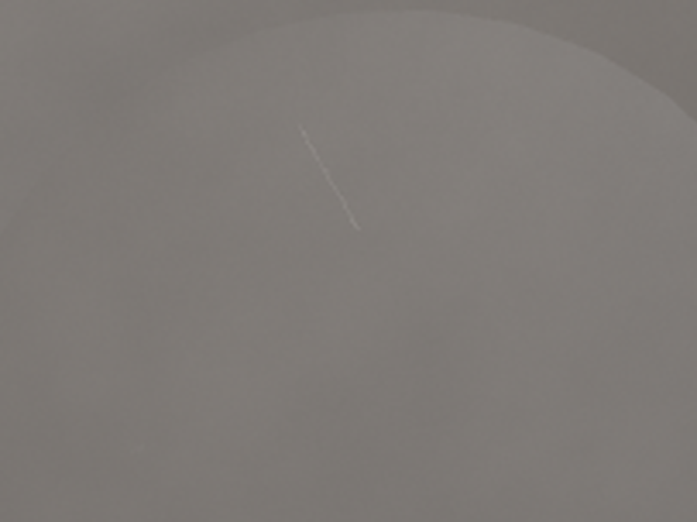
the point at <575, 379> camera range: 19 centimetres
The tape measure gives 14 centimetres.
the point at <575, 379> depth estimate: 14 centimetres
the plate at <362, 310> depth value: 13 centimetres
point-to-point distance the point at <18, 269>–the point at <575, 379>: 7 centimetres
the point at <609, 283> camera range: 14 centimetres
